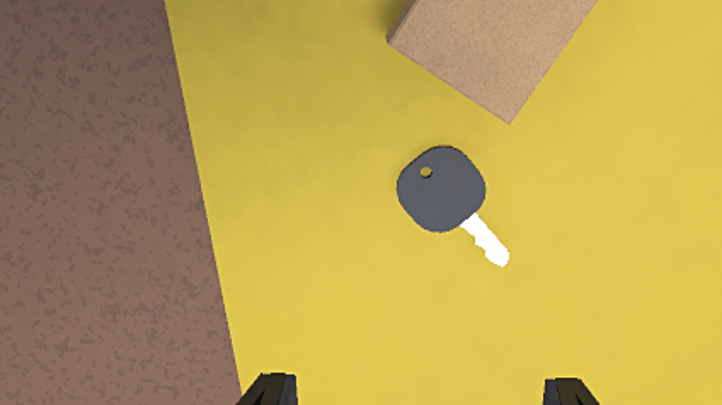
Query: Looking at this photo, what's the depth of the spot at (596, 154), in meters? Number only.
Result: 0.245
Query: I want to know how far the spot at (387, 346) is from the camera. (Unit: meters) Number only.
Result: 0.269
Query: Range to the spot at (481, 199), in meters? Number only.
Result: 0.247
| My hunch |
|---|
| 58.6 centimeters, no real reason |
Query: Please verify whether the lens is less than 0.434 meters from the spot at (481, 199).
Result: yes
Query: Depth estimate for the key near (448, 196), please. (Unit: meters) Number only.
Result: 0.247
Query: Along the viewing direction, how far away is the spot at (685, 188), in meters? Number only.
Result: 0.249
